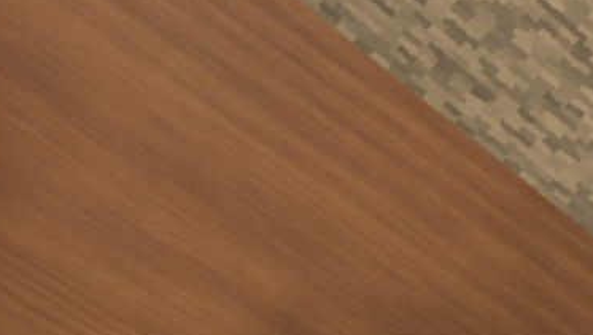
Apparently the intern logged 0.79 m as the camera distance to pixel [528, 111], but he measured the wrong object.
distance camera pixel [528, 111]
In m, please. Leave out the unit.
1.008
